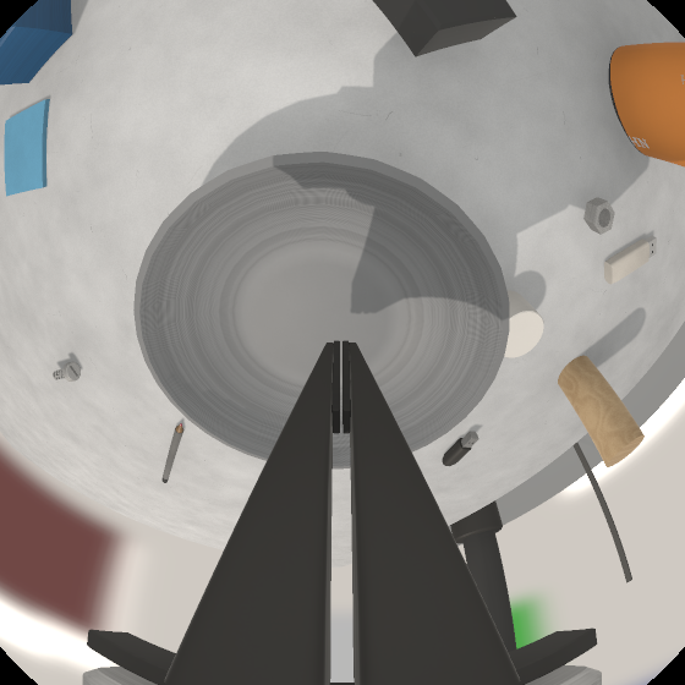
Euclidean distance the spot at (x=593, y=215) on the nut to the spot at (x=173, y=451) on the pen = 33.4 cm
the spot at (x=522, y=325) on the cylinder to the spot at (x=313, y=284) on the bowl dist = 9.8 cm
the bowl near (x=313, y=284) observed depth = 12.1 cm
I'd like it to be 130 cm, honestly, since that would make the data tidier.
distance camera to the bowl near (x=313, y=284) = 12.1 cm
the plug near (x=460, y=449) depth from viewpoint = 19.4 cm
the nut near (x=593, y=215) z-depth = 9.1 cm
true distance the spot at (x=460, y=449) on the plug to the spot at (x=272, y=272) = 18.1 cm
